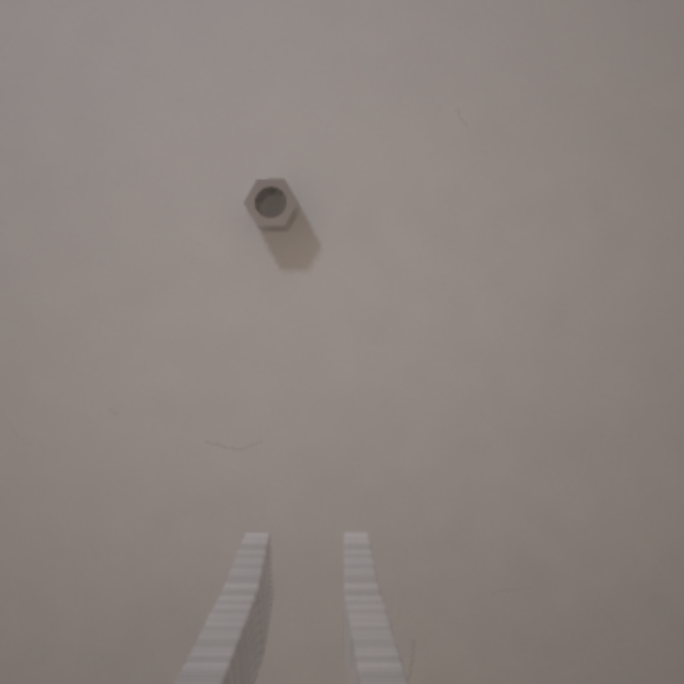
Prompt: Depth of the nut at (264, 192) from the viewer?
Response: Roughly 6.4 in from the viewpoint.

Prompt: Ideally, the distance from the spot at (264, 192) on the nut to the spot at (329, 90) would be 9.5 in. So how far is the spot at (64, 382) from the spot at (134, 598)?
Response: The distance is about 3.1 in.

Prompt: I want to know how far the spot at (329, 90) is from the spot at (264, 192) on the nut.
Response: roughly 1.7 in

